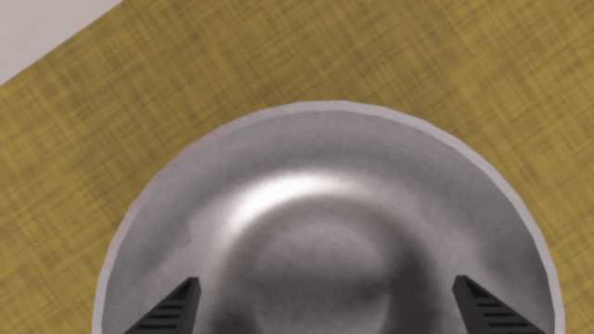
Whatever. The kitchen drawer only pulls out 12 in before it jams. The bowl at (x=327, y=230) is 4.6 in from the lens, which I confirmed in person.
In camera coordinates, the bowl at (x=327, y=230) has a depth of 4.6 in.
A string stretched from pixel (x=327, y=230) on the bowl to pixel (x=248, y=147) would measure 1.5 in.
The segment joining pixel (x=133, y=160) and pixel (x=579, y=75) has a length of 5.7 in.
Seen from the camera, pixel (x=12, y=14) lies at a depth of 27 in.
